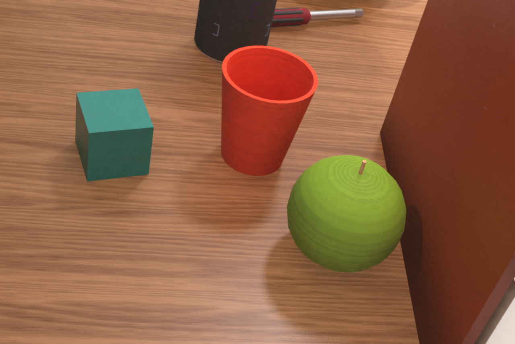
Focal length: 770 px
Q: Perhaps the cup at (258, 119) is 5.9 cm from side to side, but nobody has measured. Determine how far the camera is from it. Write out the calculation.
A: True size: about 6.0 cm
Edge pixels: (221, 110), (306, 111)
Apparent size = sqrt((306 - 221)^2 + (111 - 110)^2) = 85 px
Distance from the camera = focal length * true size / apparent size = 770 * 6.0 / 85 = 54.4 cm
